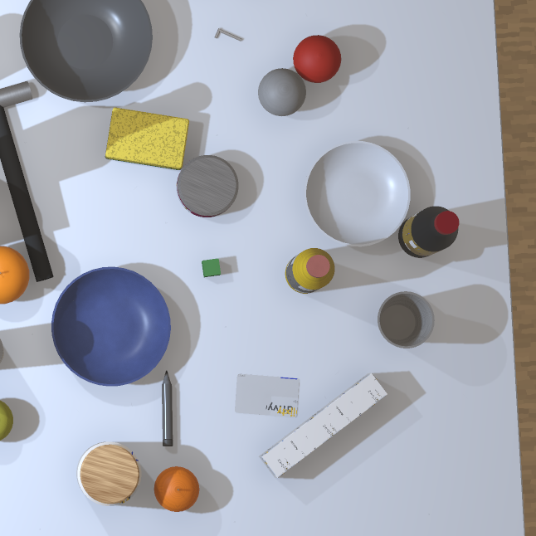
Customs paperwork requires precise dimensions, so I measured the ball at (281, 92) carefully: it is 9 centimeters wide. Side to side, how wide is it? 9 centimeters
